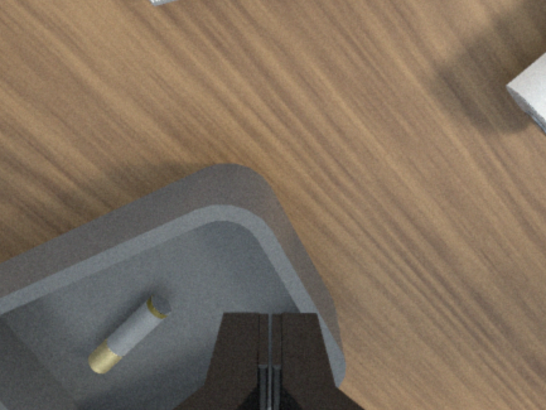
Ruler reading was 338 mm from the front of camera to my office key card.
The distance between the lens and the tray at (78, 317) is 242 mm.
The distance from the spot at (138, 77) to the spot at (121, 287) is 88 mm.
